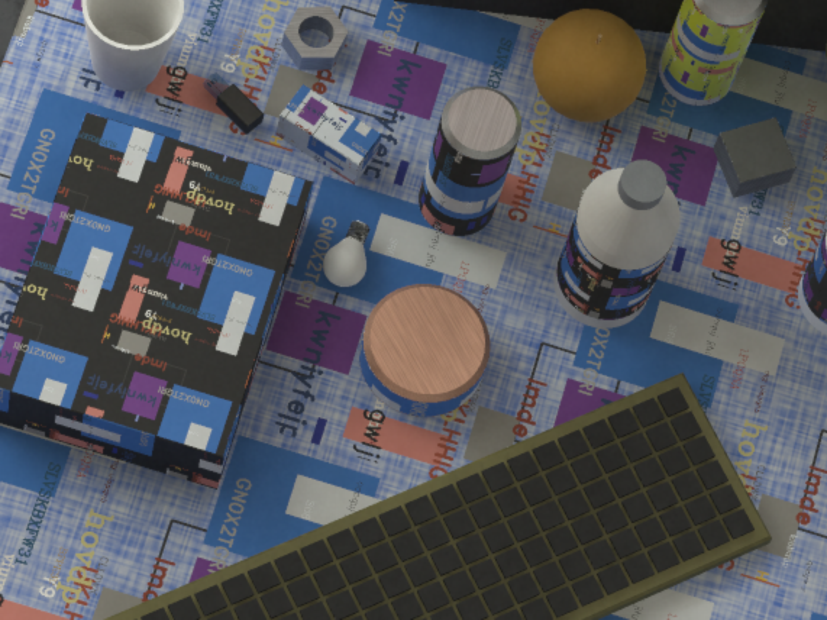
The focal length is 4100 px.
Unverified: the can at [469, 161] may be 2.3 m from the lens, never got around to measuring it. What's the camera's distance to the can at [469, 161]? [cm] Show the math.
True size ≈ 5.2 cm
Endpoints: (431, 148), (506, 173)
Size in pixels = √((506 − 431)² + (173 − 148)²) = 79 px
Depth = focal length × true size ÷ size in pixels = 4100 × 5.2 ÷ 79 = 269.9 cm
